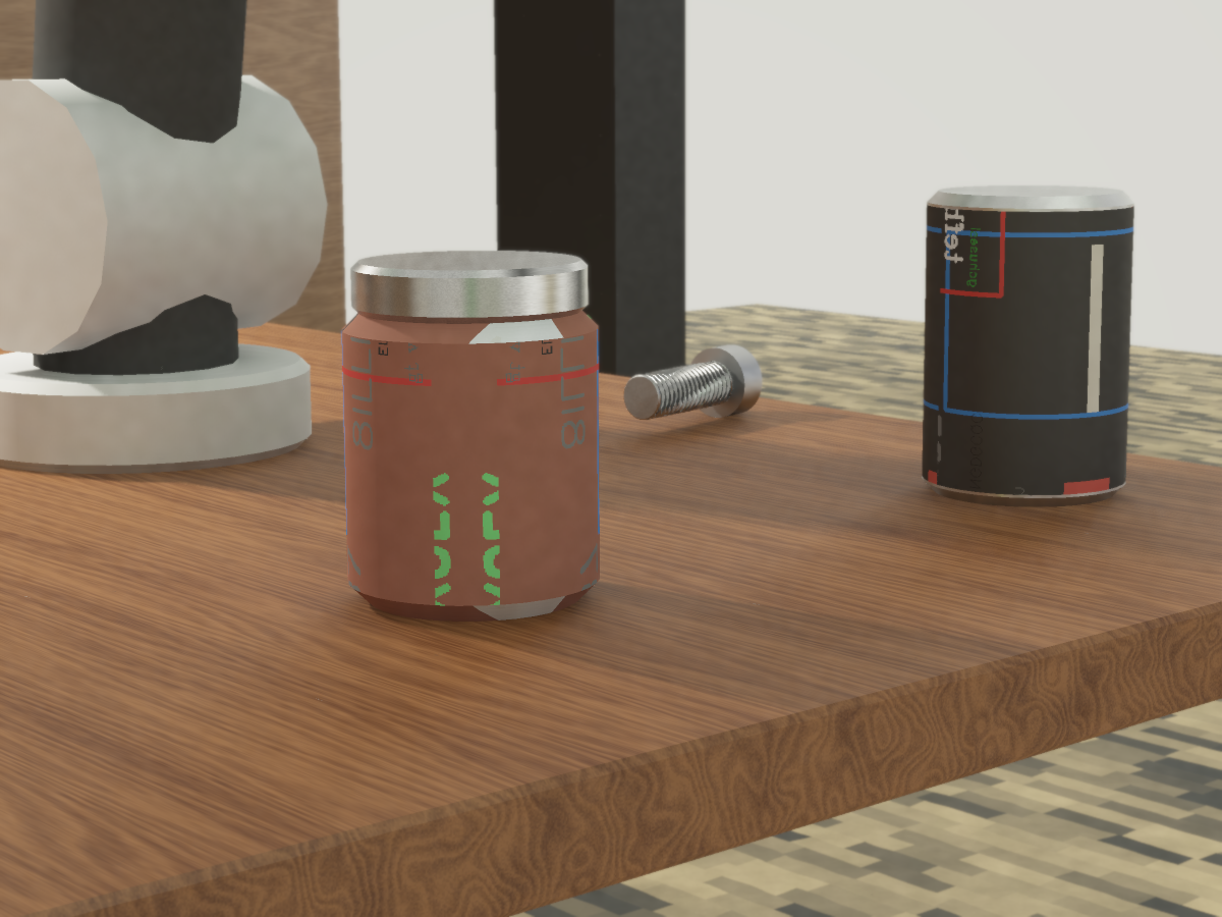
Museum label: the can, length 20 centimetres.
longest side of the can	20 centimetres
